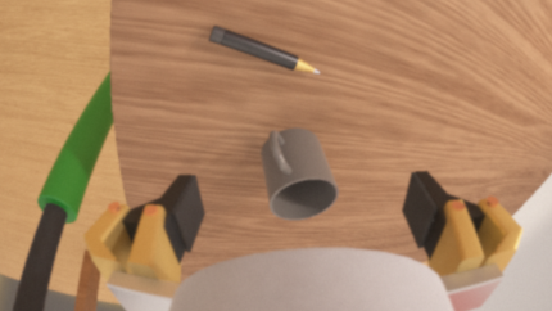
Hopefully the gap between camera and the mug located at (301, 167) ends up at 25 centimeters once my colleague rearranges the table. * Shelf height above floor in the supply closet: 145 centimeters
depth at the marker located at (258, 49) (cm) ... 27.6
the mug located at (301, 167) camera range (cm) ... 33
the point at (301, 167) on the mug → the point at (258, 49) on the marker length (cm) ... 14.5
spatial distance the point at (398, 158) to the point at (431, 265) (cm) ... 42.9
